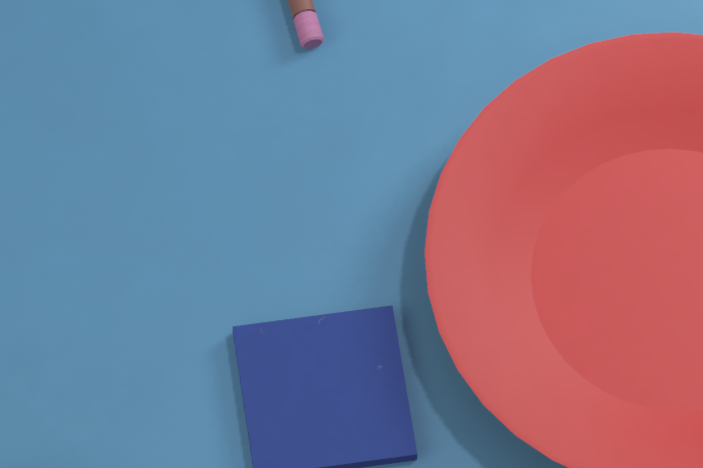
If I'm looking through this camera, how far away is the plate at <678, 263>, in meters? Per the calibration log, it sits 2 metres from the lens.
2

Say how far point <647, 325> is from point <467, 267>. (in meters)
0.1

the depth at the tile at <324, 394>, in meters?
1.96

